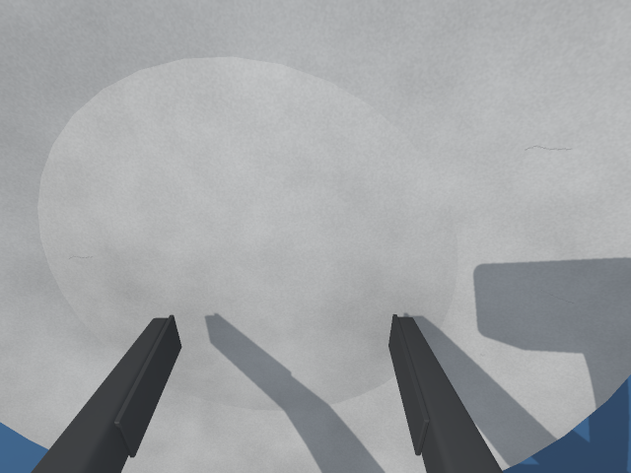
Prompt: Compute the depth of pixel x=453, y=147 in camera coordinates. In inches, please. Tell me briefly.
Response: 3.8 inches, roughly.

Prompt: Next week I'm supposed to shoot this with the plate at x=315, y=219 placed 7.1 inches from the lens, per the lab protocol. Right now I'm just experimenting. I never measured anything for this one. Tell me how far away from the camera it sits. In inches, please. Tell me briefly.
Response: About 4.5 inches.

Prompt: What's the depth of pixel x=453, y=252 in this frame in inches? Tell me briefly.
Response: Close to 4.6 inches.

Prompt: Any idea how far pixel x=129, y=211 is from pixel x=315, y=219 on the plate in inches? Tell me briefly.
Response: About 2.4 inches apart.

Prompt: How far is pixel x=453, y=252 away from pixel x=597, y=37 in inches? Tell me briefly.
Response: About 2.6 inches.

